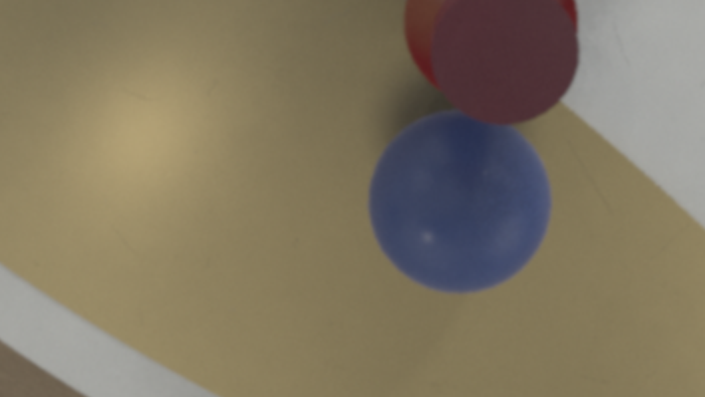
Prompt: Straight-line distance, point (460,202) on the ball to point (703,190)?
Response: ~13 cm

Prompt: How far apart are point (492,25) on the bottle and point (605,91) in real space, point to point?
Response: It's about 12.3 cm.

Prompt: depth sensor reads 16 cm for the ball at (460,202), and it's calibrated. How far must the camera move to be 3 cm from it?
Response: Going by the figure you gave, it's 13 cm.

